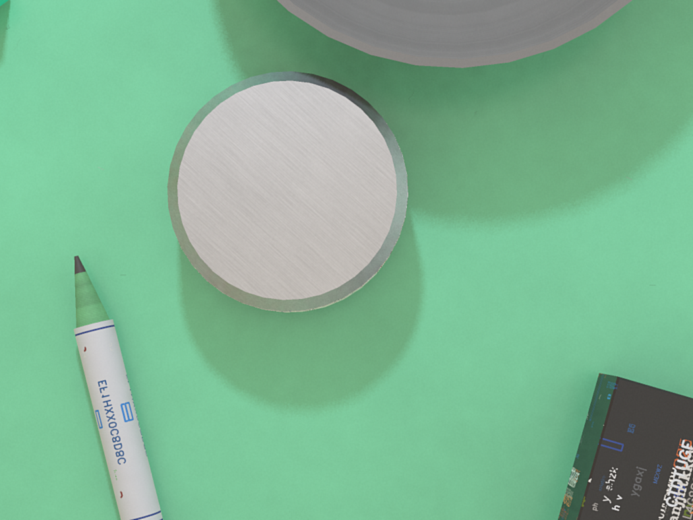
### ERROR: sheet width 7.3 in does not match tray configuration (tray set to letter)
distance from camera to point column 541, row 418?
22.5 in

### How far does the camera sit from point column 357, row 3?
21.9 in

